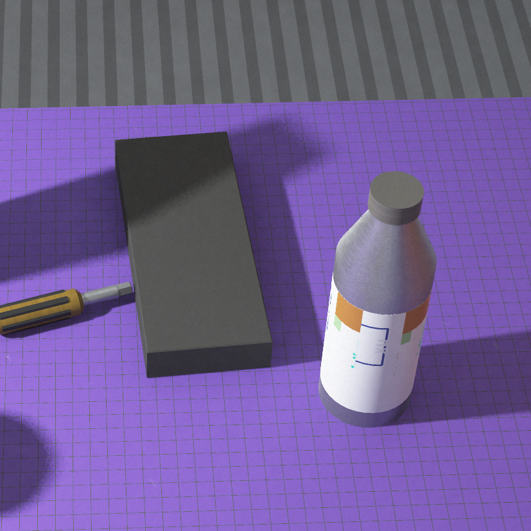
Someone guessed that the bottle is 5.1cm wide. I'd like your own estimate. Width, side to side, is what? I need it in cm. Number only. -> 5.7
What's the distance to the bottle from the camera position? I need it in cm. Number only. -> 94.6
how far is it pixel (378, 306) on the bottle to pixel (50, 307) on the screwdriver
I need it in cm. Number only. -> 23.4
